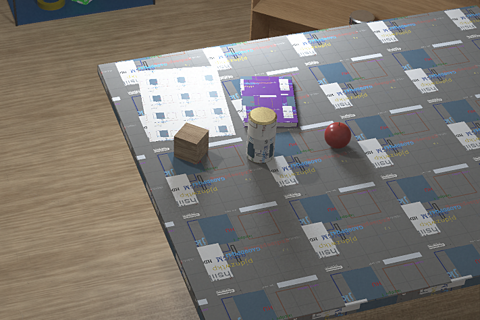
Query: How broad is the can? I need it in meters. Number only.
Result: 0.06
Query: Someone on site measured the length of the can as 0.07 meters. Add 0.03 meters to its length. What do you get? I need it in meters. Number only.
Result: 0.1
